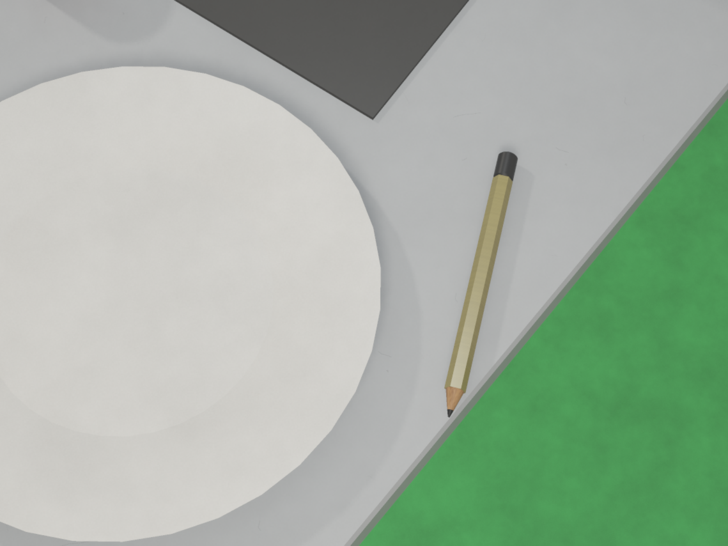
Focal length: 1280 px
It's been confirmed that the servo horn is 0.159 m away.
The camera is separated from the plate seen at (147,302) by 0.642 m.
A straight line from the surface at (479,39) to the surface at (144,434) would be 0.286 m long.
